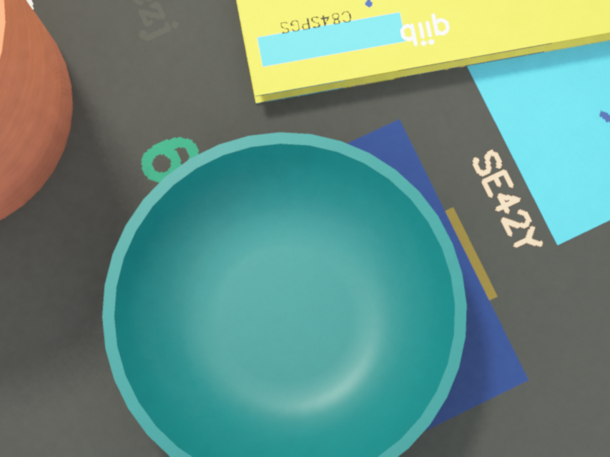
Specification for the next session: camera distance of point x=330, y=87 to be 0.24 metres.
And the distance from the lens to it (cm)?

30.4 cm

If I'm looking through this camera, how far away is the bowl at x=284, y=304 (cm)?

29.3 cm

